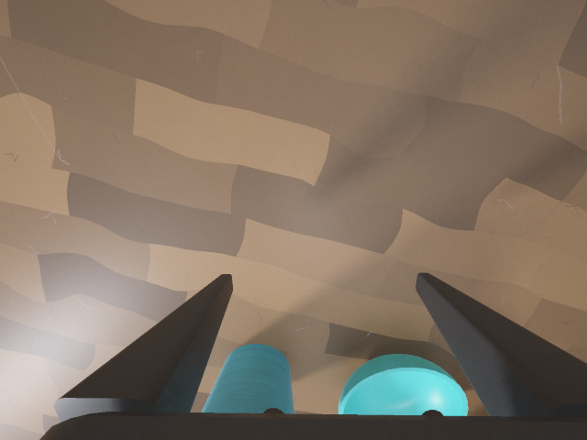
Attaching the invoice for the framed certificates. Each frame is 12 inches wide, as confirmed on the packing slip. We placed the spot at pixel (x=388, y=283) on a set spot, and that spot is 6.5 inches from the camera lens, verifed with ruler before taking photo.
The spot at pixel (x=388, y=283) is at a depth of 6.5 inches.
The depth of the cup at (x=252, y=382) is 6 inches.
